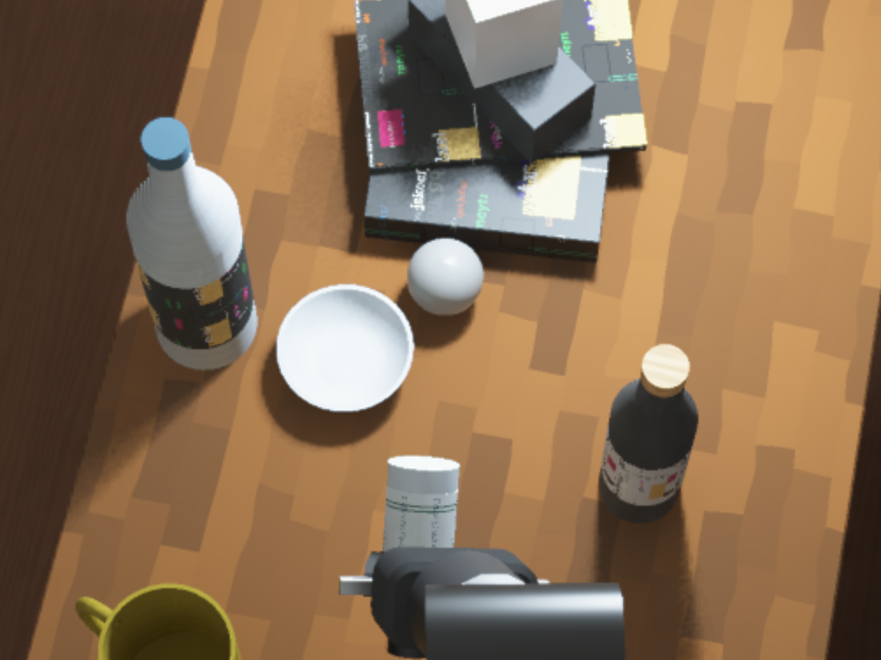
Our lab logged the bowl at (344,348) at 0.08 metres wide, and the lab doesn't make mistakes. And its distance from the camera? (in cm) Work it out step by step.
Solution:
Physical size ≈ 8.0 cm (given)
Opposite edges: (278, 347), (411, 347)
Size in the image = 411 - 278 = 133 px
Focal length ≈ 2500 px
Distance from the camera = focal length × physical size / size in the image = 2500 × 8.0 / 133 = 150.4 cm
